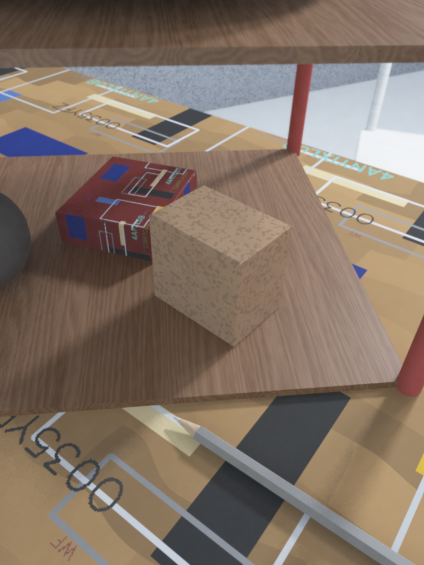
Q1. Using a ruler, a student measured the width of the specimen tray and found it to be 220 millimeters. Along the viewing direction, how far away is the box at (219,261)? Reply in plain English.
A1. The camera is separated from the box at (219,261) by 253 millimeters.

